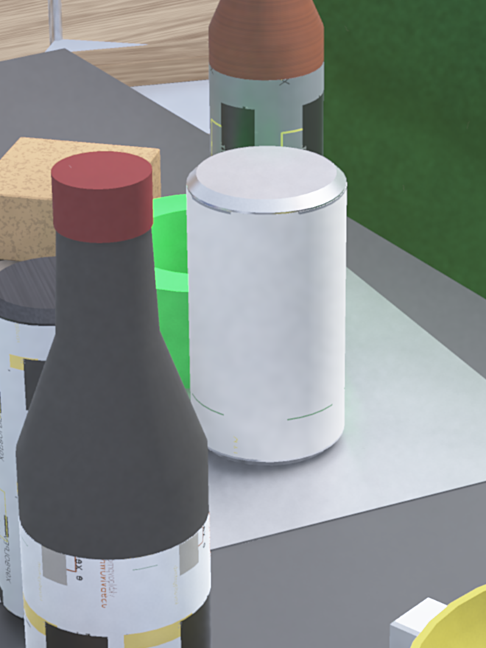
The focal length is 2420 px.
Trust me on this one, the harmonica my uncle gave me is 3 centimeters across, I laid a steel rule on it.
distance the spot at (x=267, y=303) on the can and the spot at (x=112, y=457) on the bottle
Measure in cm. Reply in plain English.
Measured point to point, the spot at (x=267, y=303) on the can and the spot at (x=112, y=457) on the bottle are 26.8 cm apart.
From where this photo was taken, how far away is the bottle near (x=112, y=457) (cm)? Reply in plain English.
The camera is separated from the bottle near (x=112, y=457) by 72.6 cm.
